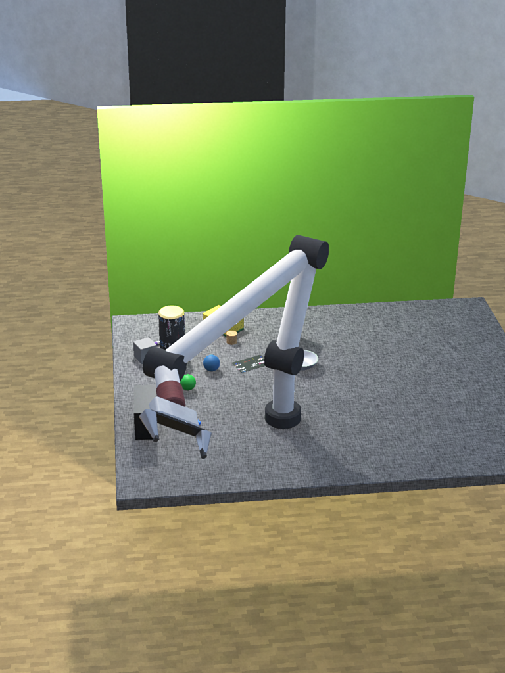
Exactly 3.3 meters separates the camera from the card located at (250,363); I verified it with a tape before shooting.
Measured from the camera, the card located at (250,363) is 3.3 meters away.
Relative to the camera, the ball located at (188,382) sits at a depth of 3.15 meters.
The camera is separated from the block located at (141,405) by 2.97 meters.
